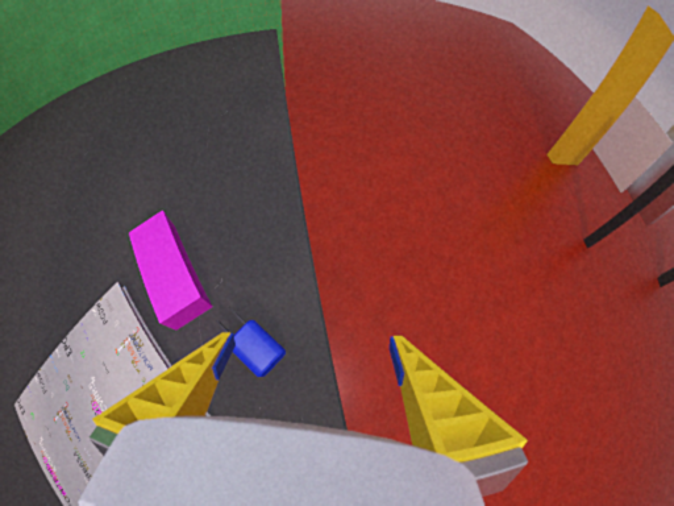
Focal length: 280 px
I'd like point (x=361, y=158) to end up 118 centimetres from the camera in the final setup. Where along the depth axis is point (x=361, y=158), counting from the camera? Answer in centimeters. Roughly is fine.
122 centimetres

